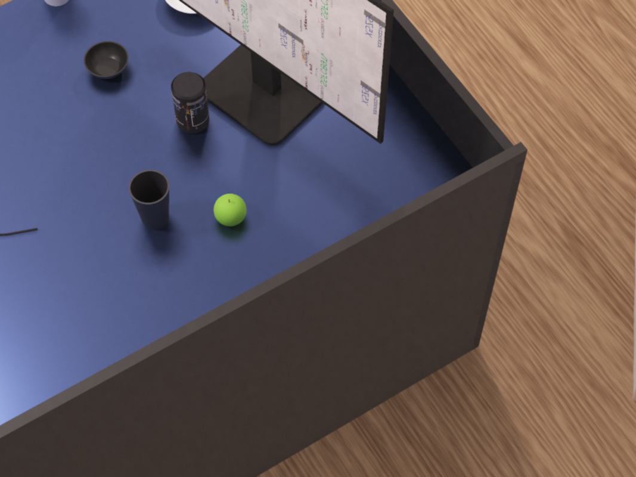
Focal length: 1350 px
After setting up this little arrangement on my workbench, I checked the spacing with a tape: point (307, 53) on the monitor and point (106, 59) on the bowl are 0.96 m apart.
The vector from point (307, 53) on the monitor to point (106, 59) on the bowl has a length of 0.96 m.
